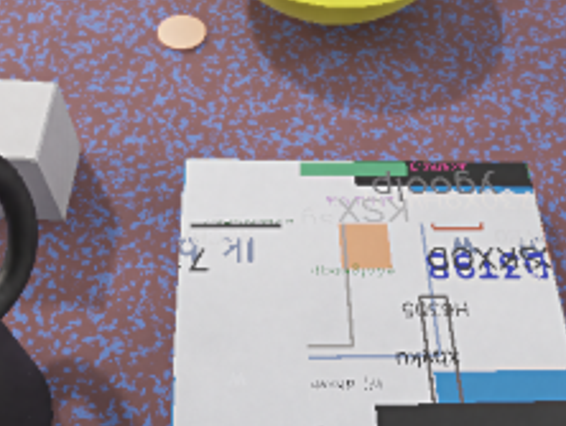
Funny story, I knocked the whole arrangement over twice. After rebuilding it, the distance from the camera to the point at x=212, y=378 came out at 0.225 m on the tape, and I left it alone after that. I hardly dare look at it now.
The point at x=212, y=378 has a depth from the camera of 0.225 m.
